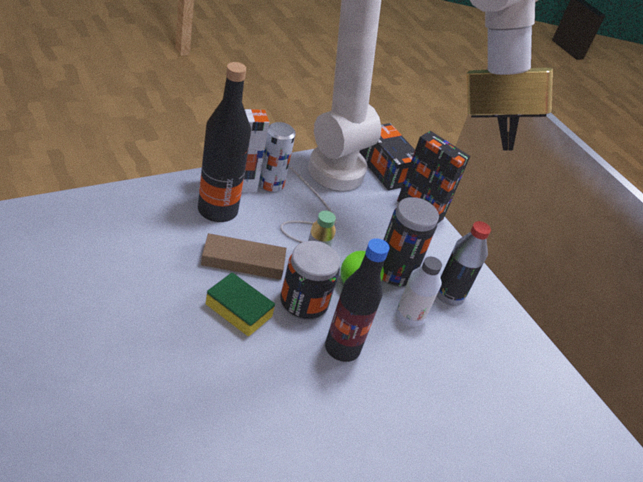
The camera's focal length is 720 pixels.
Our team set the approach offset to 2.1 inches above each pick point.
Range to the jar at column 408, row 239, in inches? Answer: 47 inches
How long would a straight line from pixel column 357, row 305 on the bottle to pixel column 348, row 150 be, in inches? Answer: 16.8 inches
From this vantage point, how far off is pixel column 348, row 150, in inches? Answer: 54.1 inches
